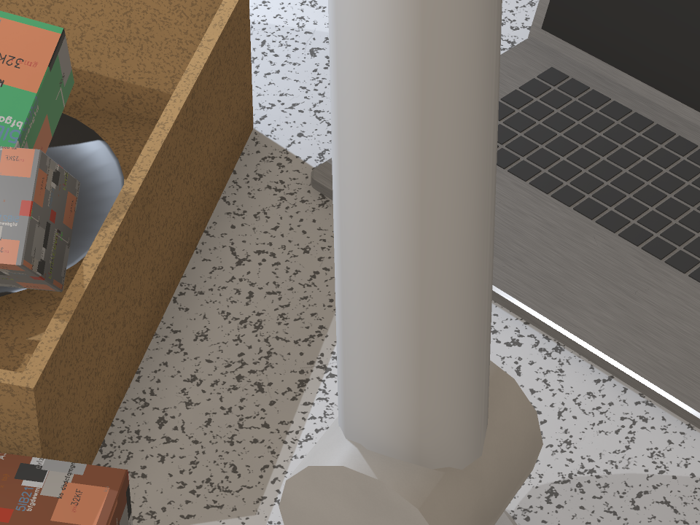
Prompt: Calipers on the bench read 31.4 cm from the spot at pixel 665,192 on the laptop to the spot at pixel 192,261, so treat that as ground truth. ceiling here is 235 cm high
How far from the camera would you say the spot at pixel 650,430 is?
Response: 131.3 cm

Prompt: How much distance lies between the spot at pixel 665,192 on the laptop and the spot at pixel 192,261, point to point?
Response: 31.4 cm

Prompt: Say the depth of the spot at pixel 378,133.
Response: 97.1 cm

